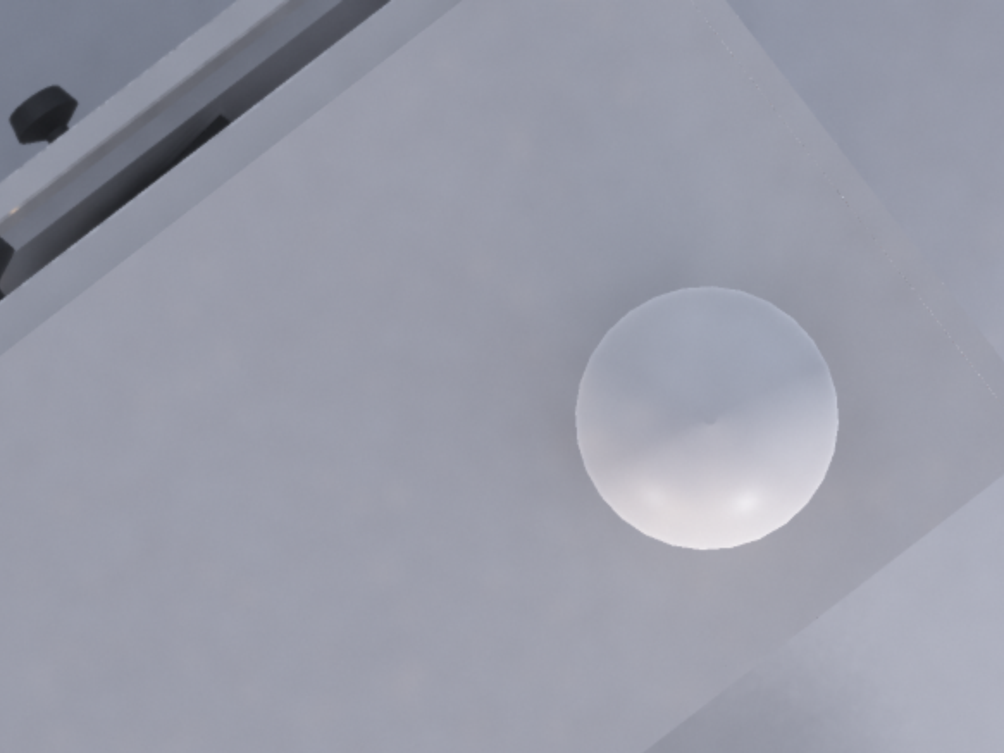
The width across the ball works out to 5.5 centimetres.
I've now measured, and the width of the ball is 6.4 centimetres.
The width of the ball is 6.4 centimetres.
